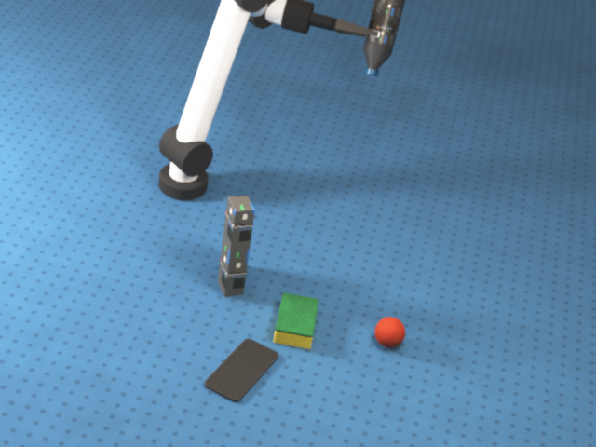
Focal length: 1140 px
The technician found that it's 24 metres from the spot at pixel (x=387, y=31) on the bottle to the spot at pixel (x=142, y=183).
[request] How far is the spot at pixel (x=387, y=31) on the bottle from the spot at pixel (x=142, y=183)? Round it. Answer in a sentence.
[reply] About 0.7 metres, going by the photo. Is 24 metres a typo?
